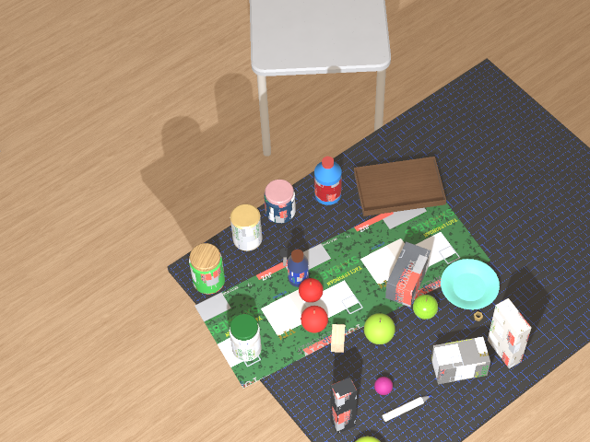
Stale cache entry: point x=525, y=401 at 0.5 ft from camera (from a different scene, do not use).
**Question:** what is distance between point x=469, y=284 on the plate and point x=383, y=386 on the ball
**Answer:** approx 1.2 ft

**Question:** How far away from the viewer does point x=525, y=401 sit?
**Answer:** The camera is 12 ft from point x=525, y=401.

